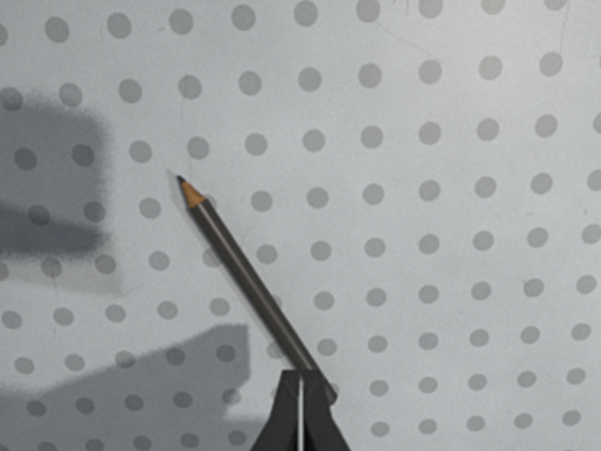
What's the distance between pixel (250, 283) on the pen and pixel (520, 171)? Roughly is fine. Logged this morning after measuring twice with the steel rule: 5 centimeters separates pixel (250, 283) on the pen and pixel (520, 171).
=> 5 centimeters.
